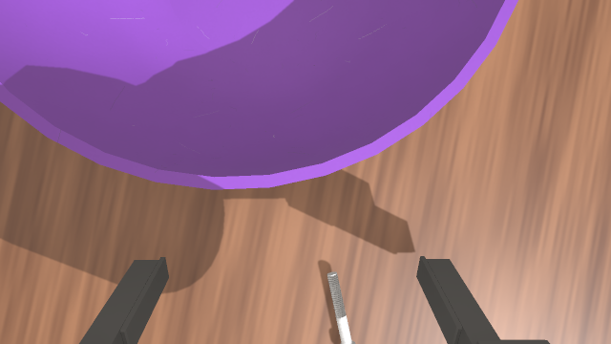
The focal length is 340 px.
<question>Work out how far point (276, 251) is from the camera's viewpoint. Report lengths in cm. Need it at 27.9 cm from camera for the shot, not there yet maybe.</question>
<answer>12.9 cm, roughly.</answer>
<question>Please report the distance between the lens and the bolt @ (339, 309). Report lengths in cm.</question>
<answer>It's 12.5 cm away.</answer>
